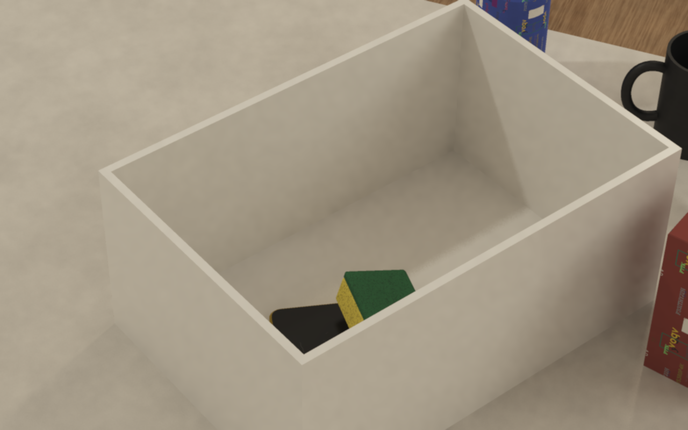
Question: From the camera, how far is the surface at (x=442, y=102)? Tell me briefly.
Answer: Somewhere near 5 ft.

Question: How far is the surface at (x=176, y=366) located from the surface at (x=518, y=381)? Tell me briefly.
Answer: ~1 ft

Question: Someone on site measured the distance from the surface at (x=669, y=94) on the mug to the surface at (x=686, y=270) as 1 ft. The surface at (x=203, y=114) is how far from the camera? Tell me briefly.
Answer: Depth: 6 ft.

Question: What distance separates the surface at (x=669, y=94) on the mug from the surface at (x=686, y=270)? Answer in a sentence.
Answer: The answer is 1 ft.

